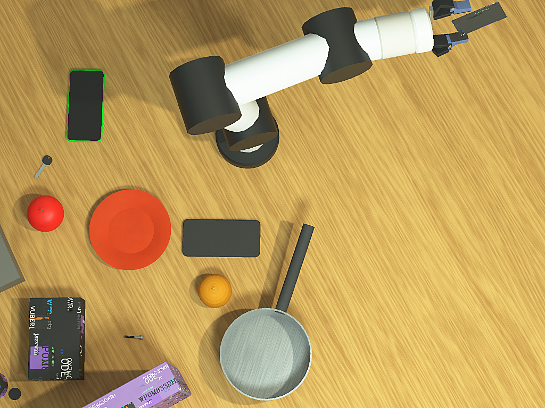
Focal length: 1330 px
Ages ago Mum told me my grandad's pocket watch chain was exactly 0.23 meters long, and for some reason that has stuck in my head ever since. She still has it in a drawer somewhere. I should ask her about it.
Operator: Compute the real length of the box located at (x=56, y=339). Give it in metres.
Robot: Approximately 0.15 meters.
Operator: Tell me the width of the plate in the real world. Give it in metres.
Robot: Approximately 0.16 meters.
